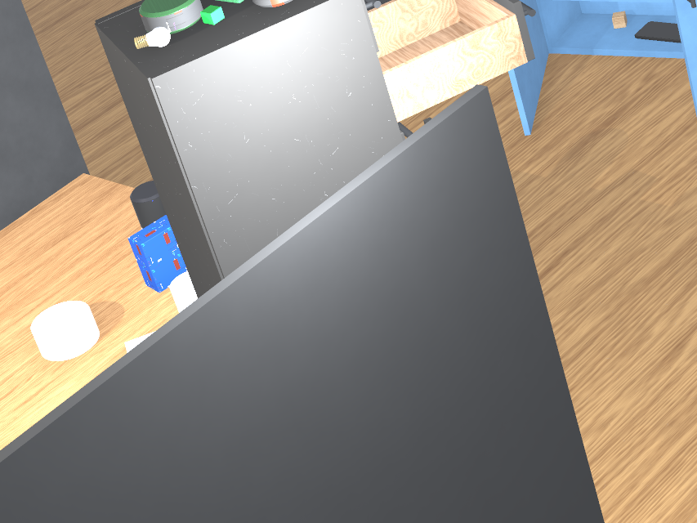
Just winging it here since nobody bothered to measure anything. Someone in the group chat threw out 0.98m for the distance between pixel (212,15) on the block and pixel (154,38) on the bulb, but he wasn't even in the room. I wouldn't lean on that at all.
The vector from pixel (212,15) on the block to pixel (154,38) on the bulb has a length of 0.09m.
